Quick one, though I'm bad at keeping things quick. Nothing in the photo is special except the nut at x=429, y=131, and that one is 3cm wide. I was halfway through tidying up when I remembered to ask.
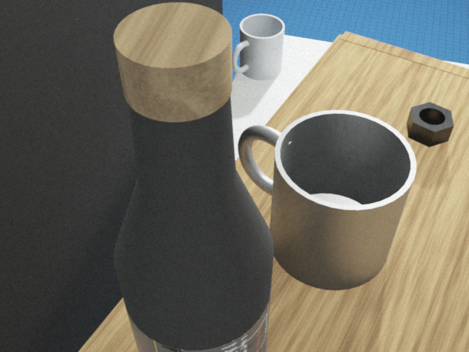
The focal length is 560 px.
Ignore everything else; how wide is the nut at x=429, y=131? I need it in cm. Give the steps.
Real span = 3.0 cm (from the question)
There's nothing to calculate: the width is 3.0 cm.
